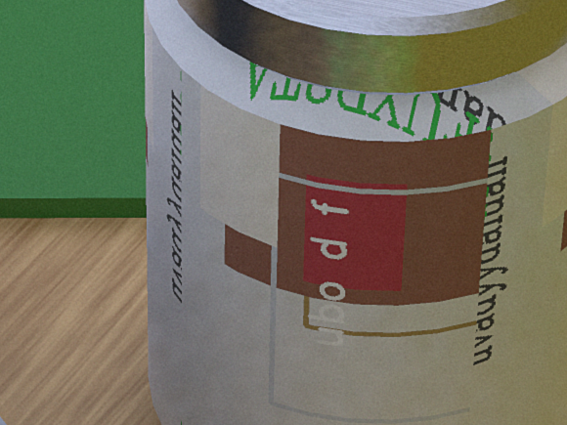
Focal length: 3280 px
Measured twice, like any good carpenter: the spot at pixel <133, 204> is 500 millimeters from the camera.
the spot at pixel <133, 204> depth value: 500 millimeters
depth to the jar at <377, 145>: 402 millimeters
